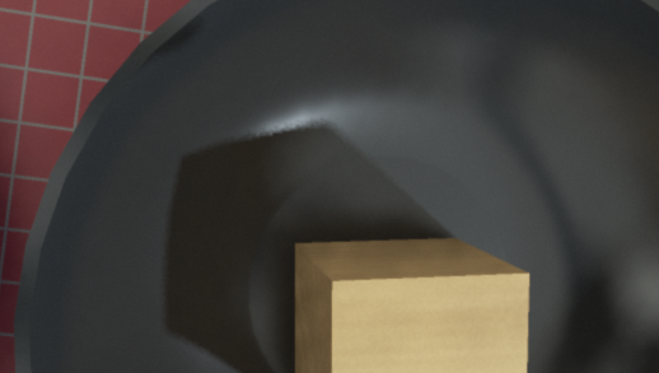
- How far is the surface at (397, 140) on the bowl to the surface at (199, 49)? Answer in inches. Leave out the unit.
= 2.5
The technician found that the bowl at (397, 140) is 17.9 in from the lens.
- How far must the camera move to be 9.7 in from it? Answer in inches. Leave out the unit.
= 8.2
